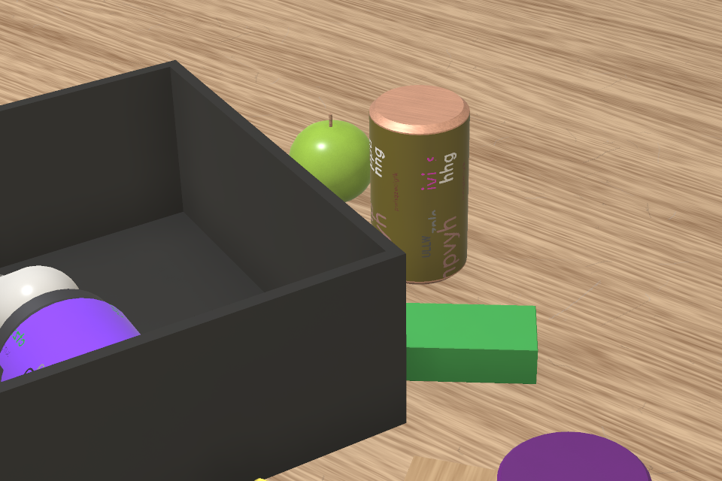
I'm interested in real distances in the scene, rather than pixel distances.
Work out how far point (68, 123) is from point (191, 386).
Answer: 0.296 meters
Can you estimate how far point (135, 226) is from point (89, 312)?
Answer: 0.249 meters
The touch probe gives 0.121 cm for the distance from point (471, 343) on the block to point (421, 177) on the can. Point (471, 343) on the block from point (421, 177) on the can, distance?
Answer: That 0.121 cm doesn't fit this picture. I'd estimate 0.121 meters.
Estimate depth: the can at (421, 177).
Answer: 1.001 meters
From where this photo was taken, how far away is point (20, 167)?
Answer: 1.045 meters
